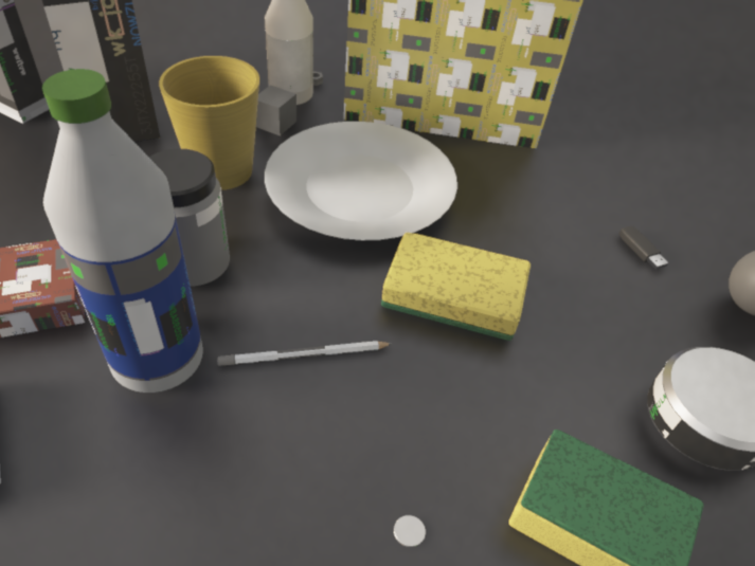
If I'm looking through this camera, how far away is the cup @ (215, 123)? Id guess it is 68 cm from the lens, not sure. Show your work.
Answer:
True size ≈ 7.5 cm
Edge pixels: (177, 134), (256, 108)
Apparent size = √((256 - 177)² + (134 - 108)²) = 83 px
Focal length ≈ 630 px
Distance = focal length × true size / apparent size = 630 × 7.5 / 83 = 56.9 cm
